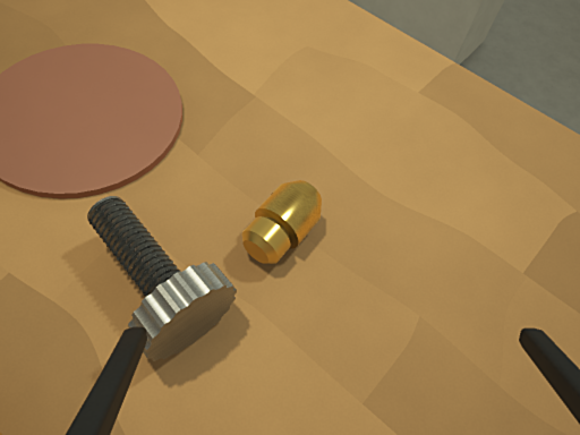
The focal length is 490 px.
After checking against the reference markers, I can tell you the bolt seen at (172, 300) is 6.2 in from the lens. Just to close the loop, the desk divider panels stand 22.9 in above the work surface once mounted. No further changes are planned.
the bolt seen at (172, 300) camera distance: 6.2 in.
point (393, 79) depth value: 10.9 in.
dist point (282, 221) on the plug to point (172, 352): 2.6 in.
